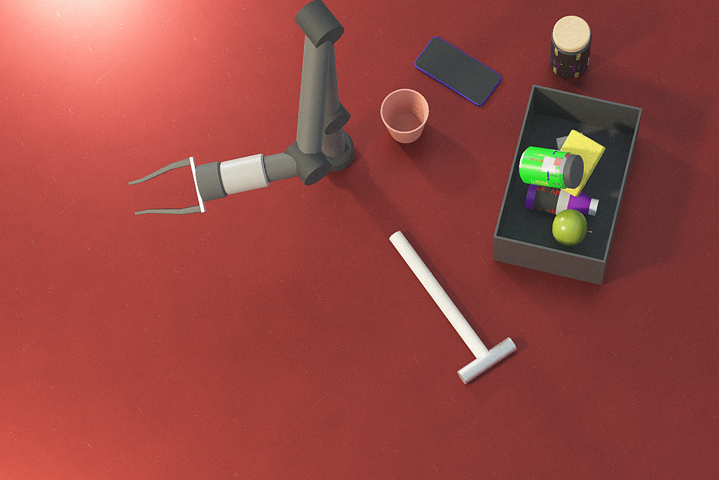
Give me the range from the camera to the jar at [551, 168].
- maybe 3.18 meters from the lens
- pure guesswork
4.04 meters

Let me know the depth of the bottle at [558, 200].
4.13 meters

